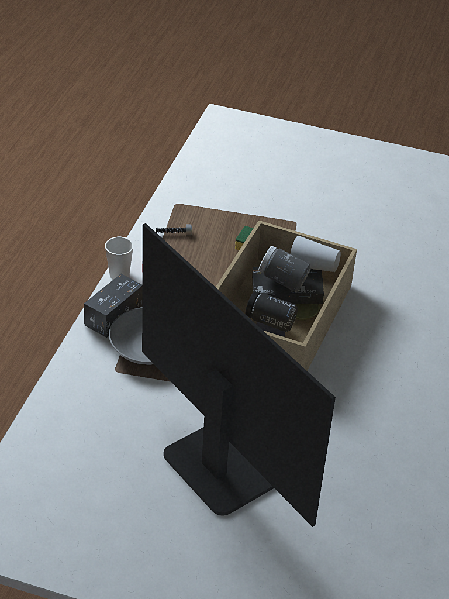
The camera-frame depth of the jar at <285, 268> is 2.87 m.
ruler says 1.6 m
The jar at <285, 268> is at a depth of 1.6 m.
